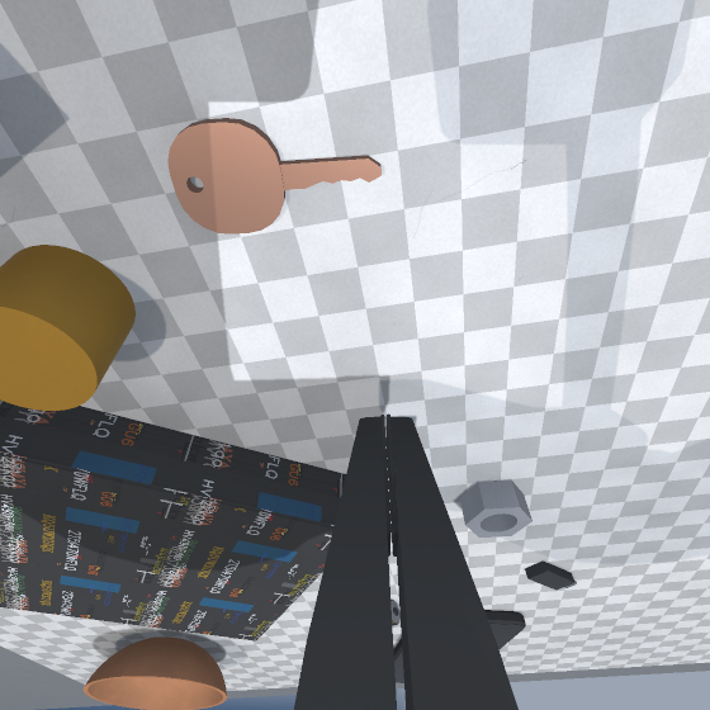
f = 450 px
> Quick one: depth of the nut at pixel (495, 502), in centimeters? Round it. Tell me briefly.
It's about 19 cm away.
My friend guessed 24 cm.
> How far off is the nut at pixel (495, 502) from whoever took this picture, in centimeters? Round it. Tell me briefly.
It's 19 cm away.
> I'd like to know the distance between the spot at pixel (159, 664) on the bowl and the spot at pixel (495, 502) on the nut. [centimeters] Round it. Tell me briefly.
The distance is about 26 cm.
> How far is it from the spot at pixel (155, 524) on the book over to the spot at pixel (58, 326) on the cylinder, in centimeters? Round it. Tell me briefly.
10 cm or so.
